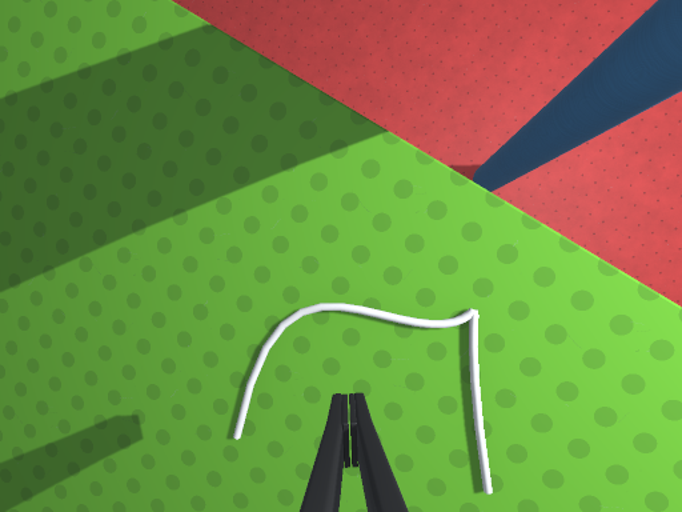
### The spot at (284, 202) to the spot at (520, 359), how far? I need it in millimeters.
approximately 223mm

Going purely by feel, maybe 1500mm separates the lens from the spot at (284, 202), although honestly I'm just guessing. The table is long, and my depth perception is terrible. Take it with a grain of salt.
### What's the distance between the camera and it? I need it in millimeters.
approximately 281mm

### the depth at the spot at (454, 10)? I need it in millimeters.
approximately 1075mm

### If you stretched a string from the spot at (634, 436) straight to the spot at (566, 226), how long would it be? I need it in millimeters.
approximately 972mm

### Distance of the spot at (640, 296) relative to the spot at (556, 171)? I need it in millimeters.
approximately 976mm

